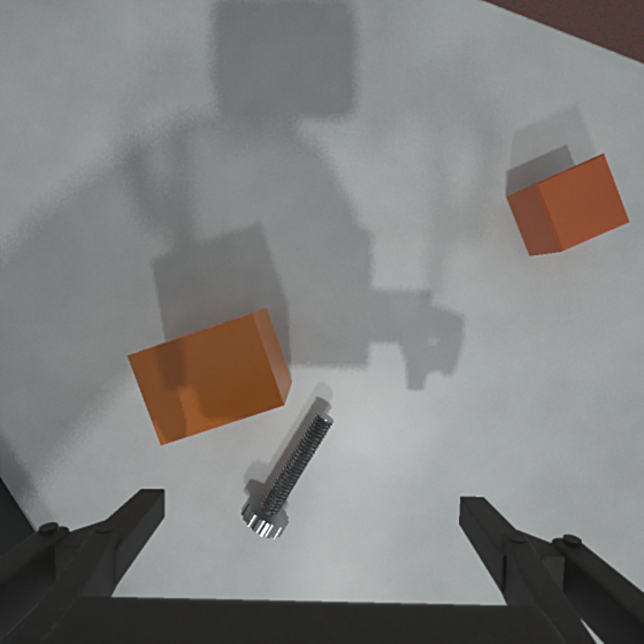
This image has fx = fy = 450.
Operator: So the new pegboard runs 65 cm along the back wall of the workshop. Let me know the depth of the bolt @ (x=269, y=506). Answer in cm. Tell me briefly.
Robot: Close to 22 cm.
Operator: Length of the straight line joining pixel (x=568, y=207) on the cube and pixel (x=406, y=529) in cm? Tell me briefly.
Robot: It's about 17.7 cm.
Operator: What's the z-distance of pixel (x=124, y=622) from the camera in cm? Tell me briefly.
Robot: Roughly 6 cm.
